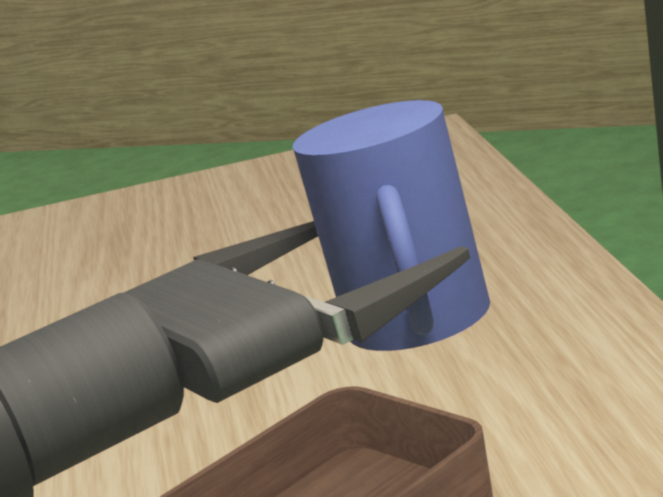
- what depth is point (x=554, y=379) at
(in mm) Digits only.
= 1096
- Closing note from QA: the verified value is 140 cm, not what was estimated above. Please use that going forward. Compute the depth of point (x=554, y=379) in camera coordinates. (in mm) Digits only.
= 1400
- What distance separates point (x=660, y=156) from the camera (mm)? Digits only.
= 2439
